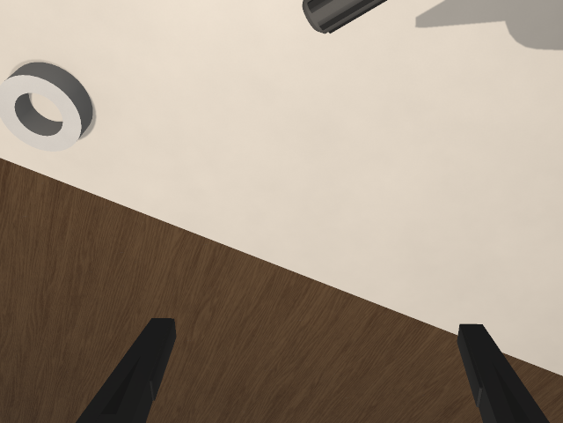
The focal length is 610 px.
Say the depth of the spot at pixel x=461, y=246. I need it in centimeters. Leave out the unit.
44.3
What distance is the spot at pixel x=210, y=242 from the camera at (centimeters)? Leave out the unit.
142.6
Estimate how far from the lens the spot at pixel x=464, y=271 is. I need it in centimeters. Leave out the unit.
45.8
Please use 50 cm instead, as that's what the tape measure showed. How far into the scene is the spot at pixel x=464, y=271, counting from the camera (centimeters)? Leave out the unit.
50
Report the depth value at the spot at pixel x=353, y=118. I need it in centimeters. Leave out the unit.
42.8
